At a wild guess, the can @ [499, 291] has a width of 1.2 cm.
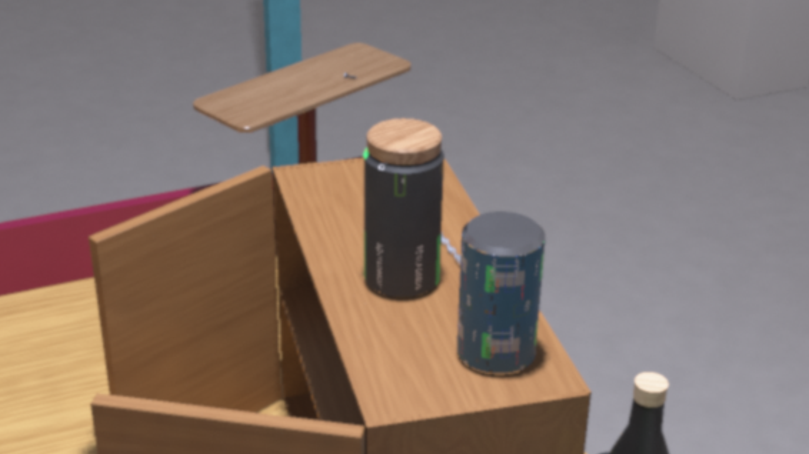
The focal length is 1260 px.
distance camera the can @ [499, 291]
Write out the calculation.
True size ≈ 6.3 cm
Edges: (459, 290), (538, 296)
Size in pixels = √((538 − 459)² + (296 − 290)²) = 79 px
Depth = focal length × true size ÷ size in pixels = 1260 × 6.3 ÷ 79 = 100.5 cm
